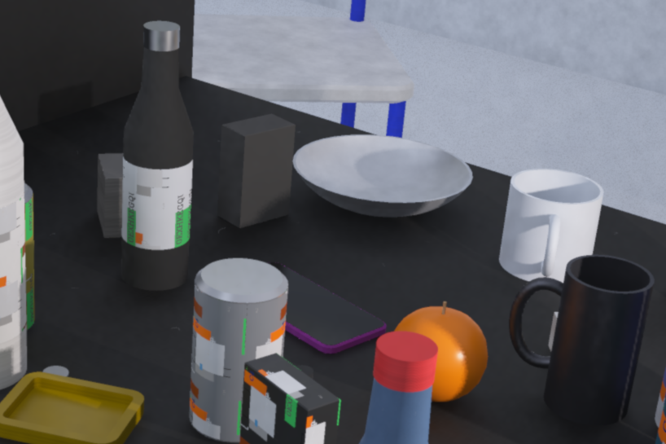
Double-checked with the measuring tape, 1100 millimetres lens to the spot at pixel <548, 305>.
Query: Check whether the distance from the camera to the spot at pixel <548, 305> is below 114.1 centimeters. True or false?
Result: true
